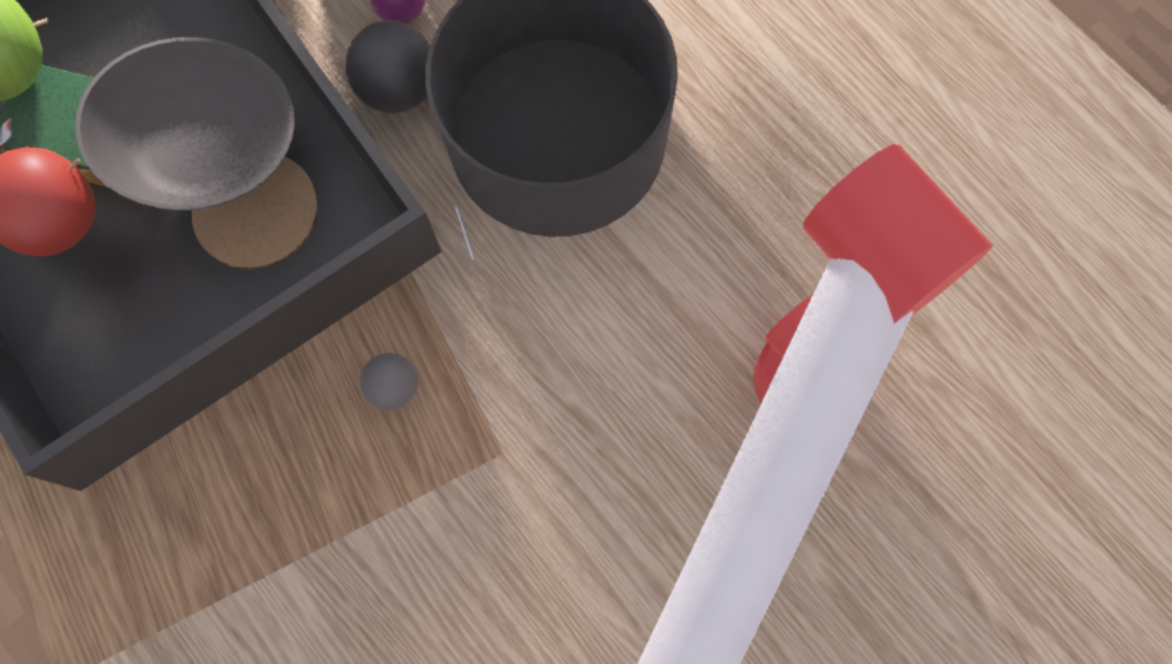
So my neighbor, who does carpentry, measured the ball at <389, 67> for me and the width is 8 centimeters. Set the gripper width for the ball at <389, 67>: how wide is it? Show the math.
True size ≈ 8.0 cm (as stated)
So the width is 8.0 cm.
